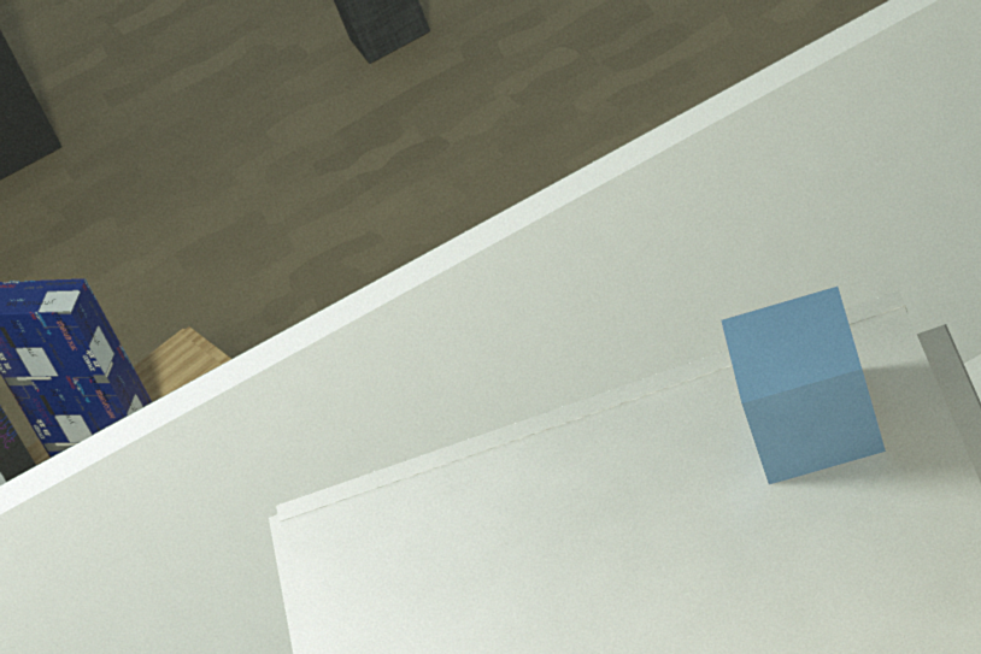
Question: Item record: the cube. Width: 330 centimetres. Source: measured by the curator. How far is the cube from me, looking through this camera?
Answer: That's 94.6 centimetres.

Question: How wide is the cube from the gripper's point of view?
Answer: About 4 centimetres, going by the photo. Is 330 centimetres a typo?

